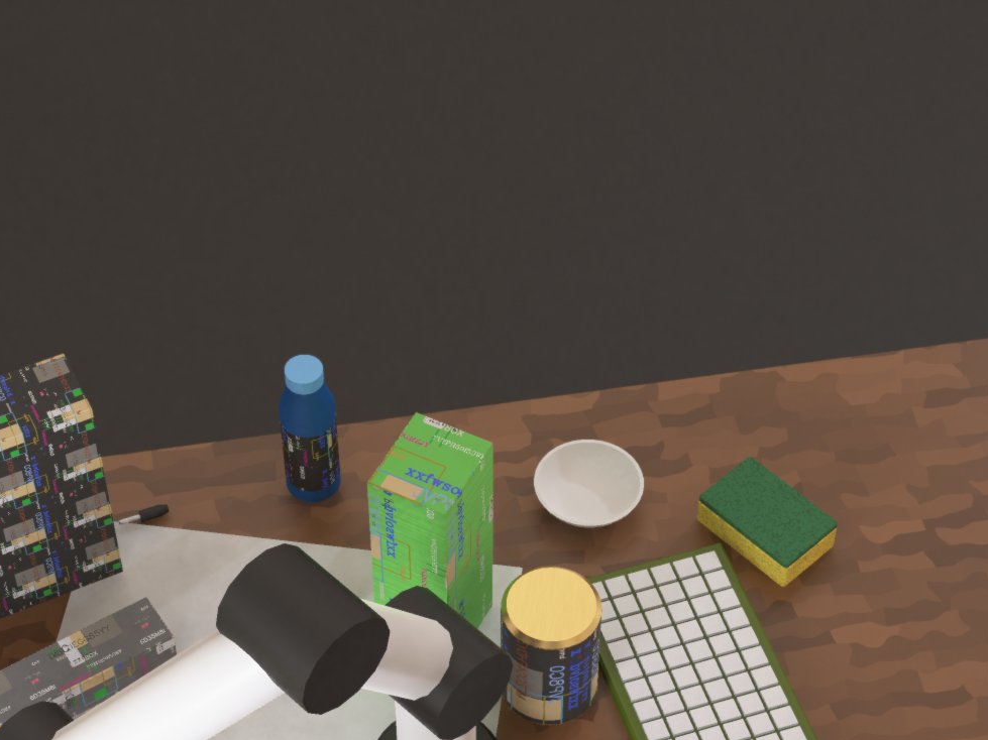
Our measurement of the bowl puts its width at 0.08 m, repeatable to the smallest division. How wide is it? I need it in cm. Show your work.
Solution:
Real span = 8.0 cm (your figure)
No estimate is needed, so the answer is 8.0 cm.
